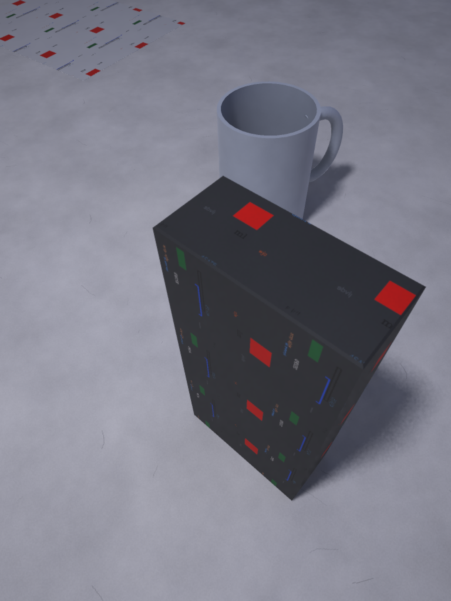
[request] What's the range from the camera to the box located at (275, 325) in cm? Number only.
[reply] 12.7
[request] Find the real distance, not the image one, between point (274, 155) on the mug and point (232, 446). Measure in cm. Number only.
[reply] 20.2
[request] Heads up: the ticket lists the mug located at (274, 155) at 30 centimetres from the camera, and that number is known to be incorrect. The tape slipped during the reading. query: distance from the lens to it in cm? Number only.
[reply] 30.3
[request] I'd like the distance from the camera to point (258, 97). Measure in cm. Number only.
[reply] 34.3
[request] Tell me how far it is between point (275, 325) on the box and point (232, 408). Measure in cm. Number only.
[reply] 9.9
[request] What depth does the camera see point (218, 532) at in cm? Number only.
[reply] 24.3
